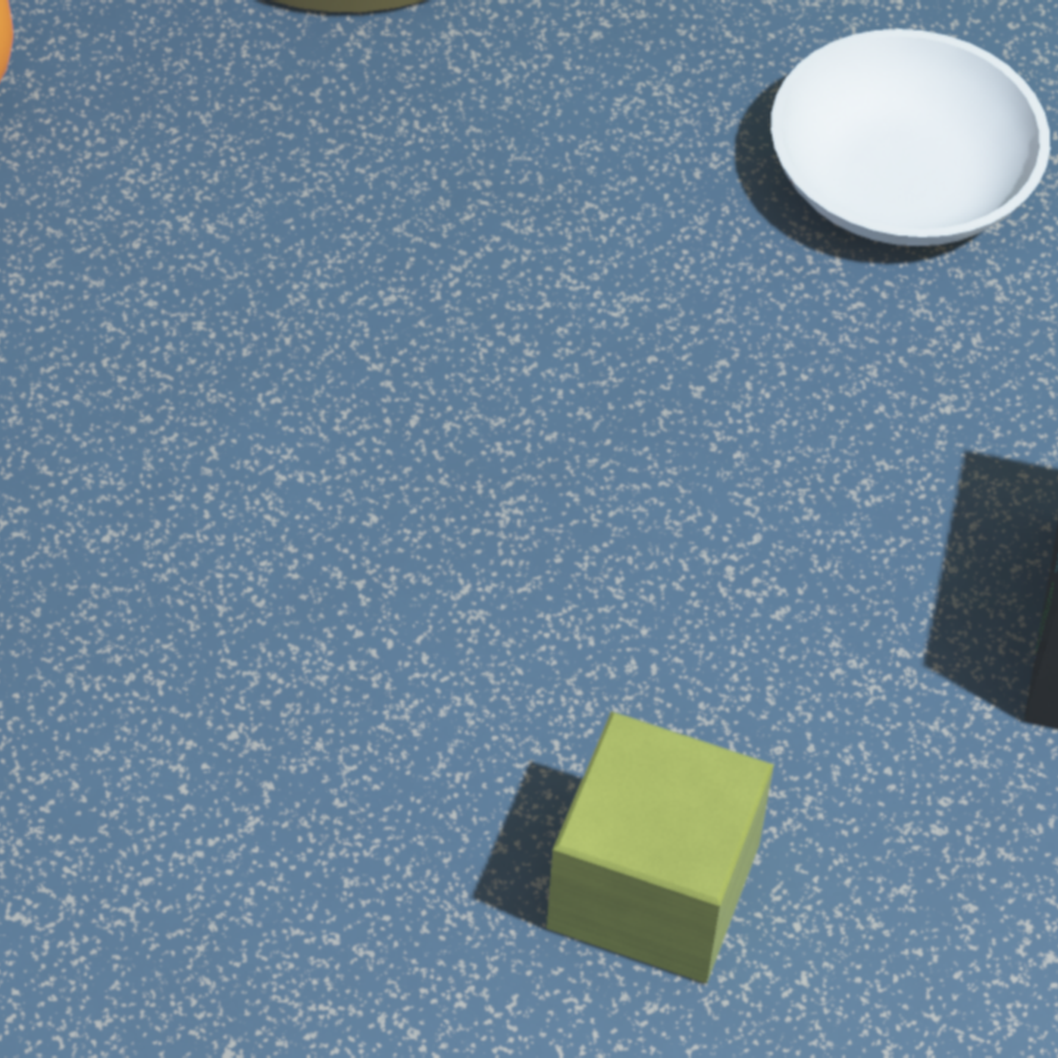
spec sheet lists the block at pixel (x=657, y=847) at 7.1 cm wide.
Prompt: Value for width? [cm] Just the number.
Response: 7.1

